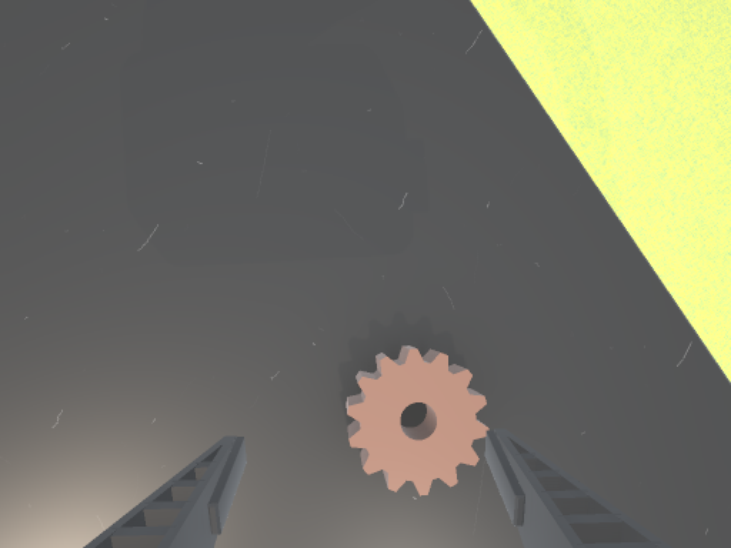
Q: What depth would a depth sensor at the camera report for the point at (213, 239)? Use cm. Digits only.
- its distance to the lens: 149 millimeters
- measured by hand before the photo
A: 14.9
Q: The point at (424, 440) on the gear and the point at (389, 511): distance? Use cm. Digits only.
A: 3
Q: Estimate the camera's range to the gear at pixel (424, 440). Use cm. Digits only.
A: 13.3
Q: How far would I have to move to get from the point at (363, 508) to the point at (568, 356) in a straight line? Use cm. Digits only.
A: 7.9
